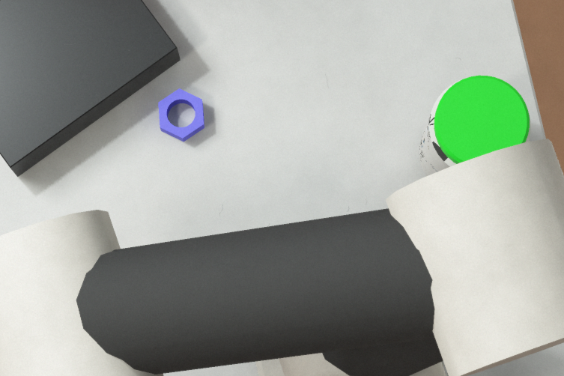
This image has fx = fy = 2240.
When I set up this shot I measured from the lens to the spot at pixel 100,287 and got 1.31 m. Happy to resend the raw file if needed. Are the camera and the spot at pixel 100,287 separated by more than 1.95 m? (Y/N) N.
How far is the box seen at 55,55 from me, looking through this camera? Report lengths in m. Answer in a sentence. The depth of the box seen at 55,55 is 1.61 m.
